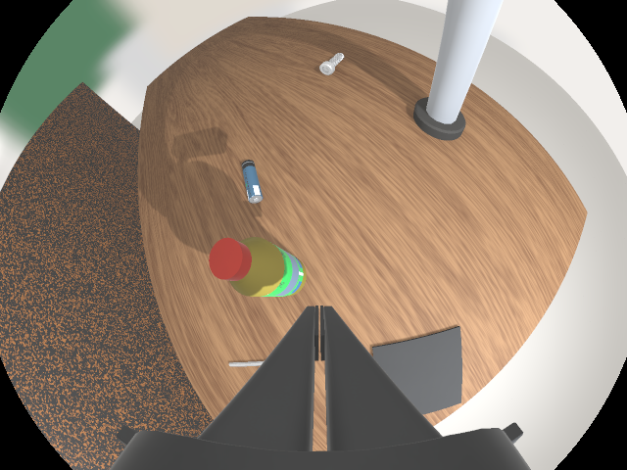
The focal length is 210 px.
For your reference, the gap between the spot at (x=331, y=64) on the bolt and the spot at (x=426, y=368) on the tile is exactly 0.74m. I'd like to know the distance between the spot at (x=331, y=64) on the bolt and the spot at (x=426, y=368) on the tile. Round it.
0.74m
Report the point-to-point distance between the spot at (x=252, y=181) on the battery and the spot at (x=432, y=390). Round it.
0.51m
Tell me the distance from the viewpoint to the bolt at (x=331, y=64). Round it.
0.45m
